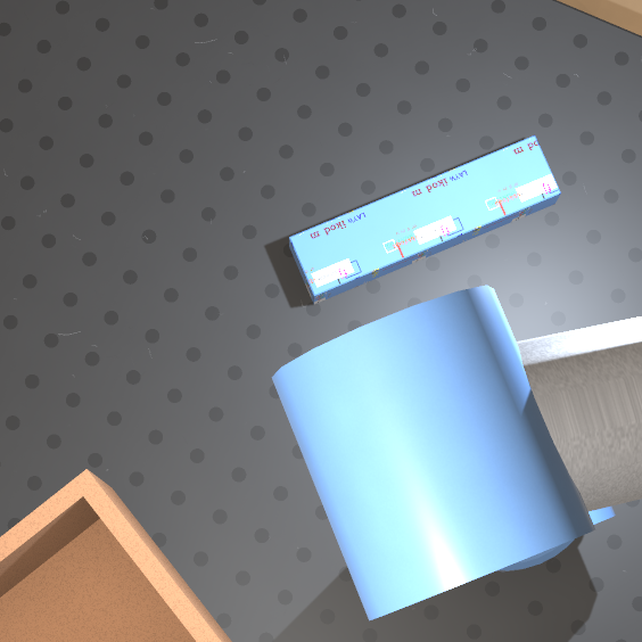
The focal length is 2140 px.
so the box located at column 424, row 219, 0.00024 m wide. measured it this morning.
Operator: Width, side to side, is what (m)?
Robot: I think there's been a mix-up: it looks like 0.05 m, not 0.00024 m.
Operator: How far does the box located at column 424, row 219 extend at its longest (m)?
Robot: 0.18 m
